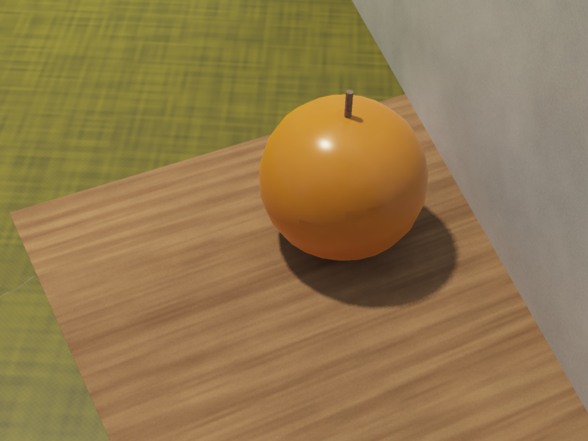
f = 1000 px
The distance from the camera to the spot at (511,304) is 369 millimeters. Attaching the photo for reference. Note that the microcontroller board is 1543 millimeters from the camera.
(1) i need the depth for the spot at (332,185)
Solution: 344 millimeters
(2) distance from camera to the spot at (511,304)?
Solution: 369 millimeters
